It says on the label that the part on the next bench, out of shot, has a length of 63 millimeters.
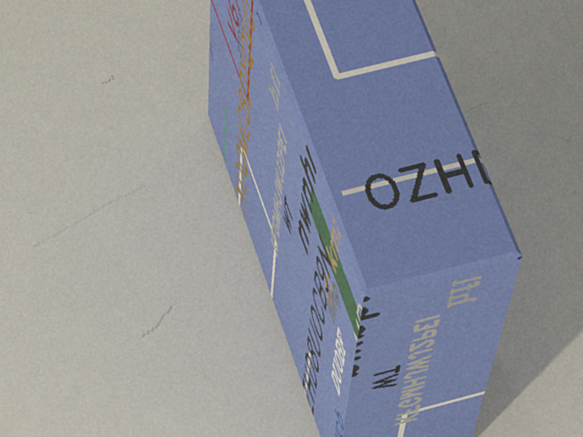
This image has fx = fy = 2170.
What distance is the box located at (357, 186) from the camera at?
The box located at (357, 186) sits about 347 millimeters away.
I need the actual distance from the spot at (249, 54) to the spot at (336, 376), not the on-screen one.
About 58 millimeters, straight-line.
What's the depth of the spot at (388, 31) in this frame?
362 millimeters from the camera.
